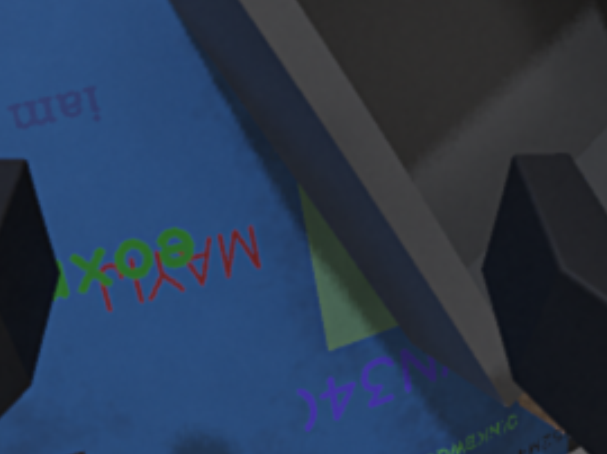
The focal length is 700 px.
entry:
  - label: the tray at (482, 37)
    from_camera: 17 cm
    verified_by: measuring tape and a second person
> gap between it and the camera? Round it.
17 cm
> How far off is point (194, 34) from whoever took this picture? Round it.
roughly 15 cm
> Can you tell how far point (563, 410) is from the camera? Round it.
roughly 8 cm
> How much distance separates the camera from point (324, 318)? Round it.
roughly 17 cm
